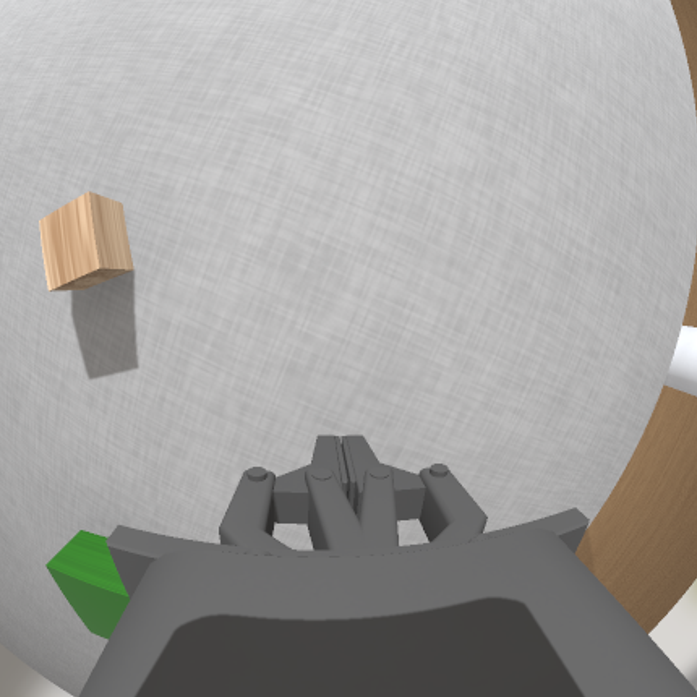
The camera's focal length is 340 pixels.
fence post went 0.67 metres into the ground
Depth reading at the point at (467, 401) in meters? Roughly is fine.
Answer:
0.12 metres.
